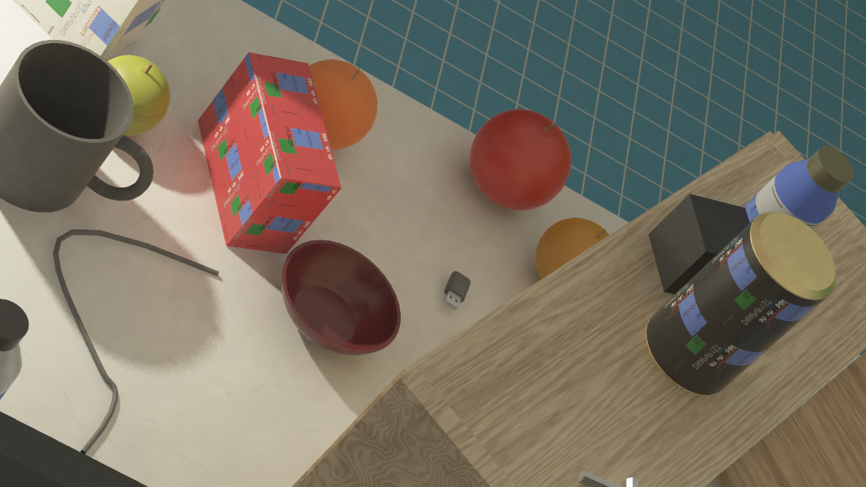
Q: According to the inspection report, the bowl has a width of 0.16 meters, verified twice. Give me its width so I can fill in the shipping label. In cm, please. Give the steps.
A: Physical size ≈ 16.0 cm, as given
Answer: 16.0 cm
